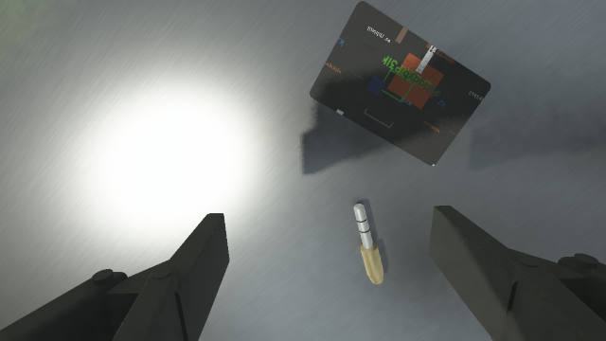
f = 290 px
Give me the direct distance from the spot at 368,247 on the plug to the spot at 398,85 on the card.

approx. 9.7 cm

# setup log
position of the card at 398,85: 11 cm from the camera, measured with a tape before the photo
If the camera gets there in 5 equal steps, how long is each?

2.2 cm

